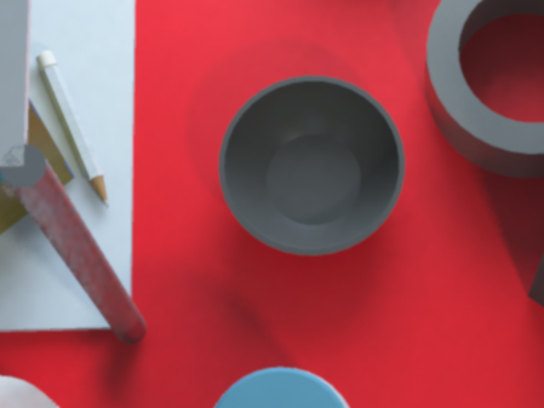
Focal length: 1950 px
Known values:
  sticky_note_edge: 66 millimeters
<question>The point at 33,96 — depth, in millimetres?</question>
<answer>About 1037 millimeters</answer>
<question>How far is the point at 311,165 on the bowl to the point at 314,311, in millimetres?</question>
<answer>About 77 millimeters</answer>
